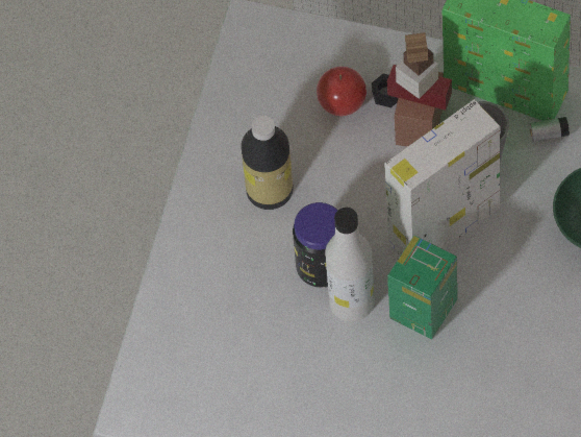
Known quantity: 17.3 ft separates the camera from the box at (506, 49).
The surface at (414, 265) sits 16.9 ft from the camera.
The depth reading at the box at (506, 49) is 17.3 ft.
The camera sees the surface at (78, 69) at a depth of 20.9 ft.
